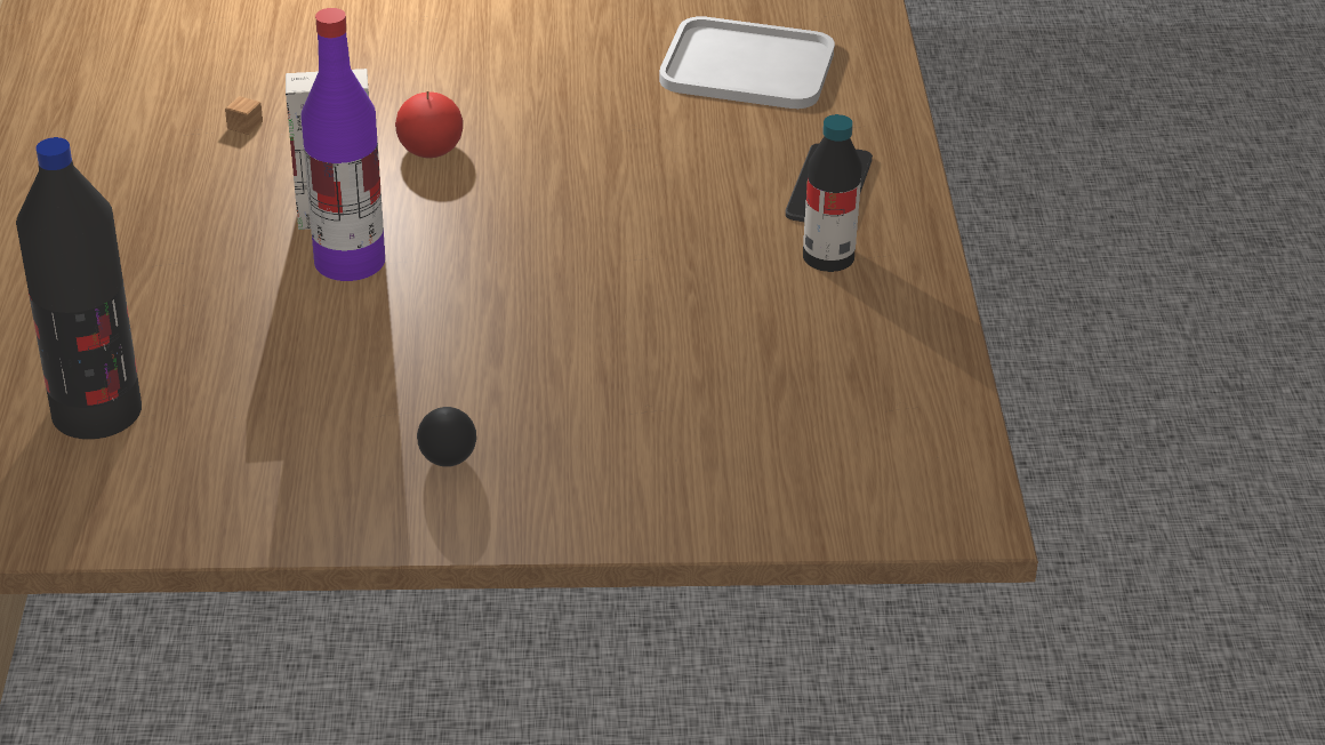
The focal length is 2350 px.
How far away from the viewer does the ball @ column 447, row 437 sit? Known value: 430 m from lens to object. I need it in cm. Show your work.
430 m can't be right, so I'll go by the picture.
Real size: about 5.5 cm
Endpoints: (417, 437), (475, 437)
Size in pixels = 475 - 417 = 58 px
Depth = focal length * real size / size in pixels = 2350 * 5.5 / 58 = 222.8 cm
